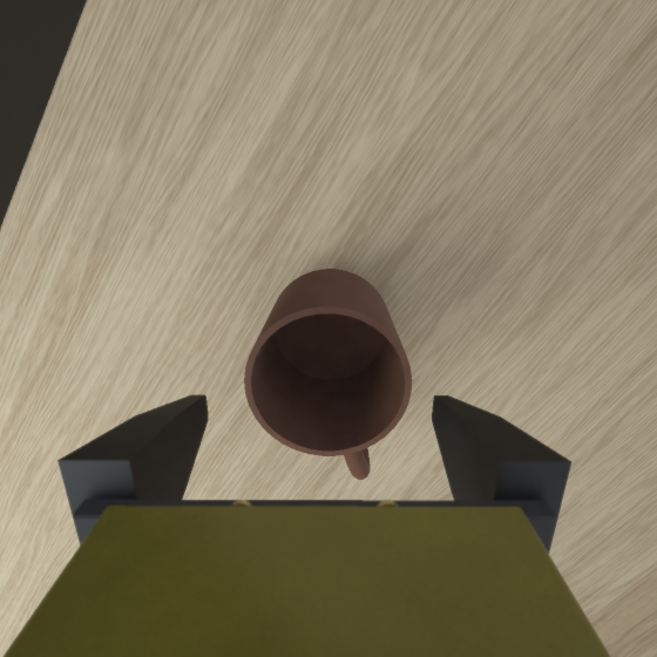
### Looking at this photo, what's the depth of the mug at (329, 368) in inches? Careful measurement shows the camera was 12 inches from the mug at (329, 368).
12 inches

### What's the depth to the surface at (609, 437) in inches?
12.9 inches

